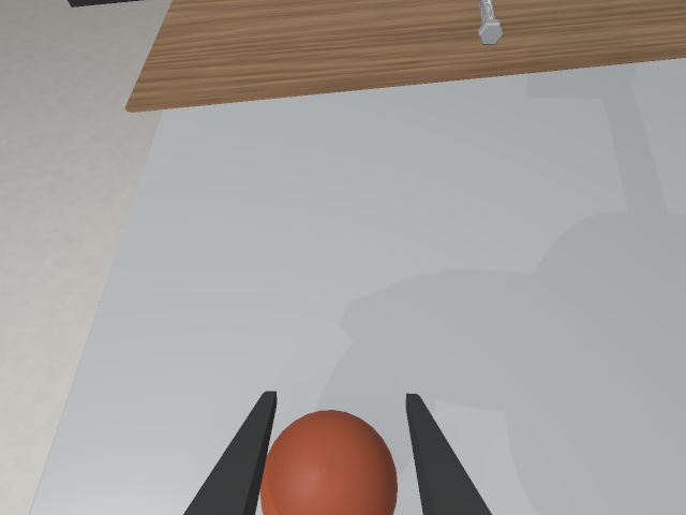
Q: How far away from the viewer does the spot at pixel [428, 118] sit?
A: It's about 10.1 in away.
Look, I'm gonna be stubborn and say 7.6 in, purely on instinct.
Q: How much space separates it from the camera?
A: 10.1 in or so.
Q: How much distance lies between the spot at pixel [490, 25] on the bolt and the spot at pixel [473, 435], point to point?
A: 11.4 in
